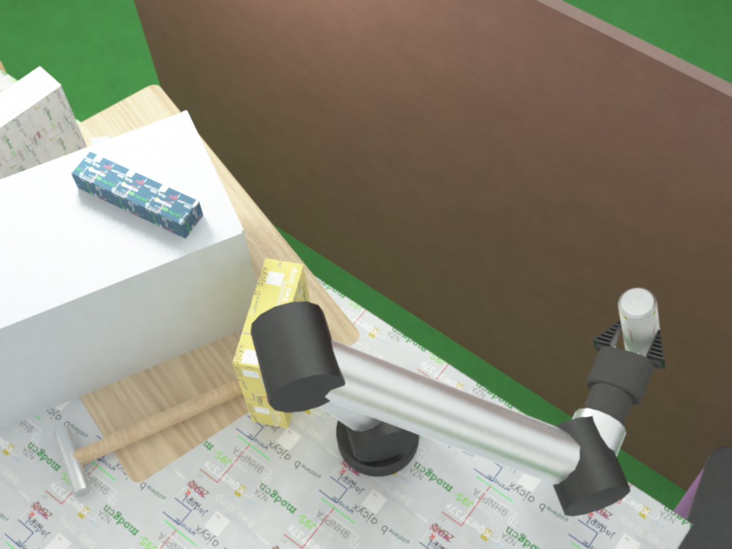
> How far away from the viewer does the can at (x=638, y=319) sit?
1.46 metres
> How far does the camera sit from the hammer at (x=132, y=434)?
1.59 metres
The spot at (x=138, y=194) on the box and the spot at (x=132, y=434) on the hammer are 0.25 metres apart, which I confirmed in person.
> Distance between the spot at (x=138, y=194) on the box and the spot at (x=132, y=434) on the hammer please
0.25 metres
